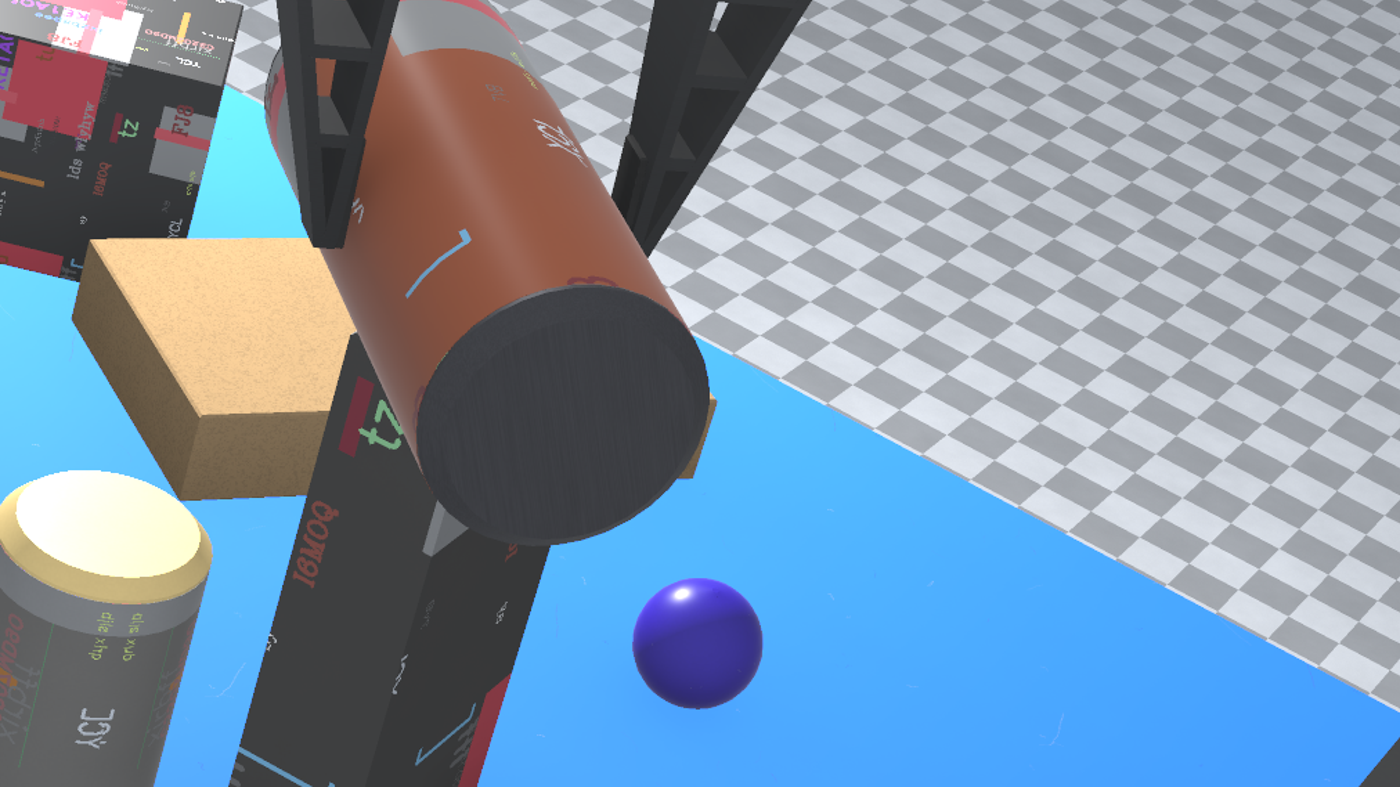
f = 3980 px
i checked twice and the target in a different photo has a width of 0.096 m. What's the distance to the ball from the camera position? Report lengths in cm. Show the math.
Actual span: about 3.9 cm
Opposite edges: (632, 643), (761, 643)
Span in pixels = 761 - 632 = 129 px
Depth = focal length * actual span / span in pixels = 3980 * 3.9 / 129 = 120.3 cm
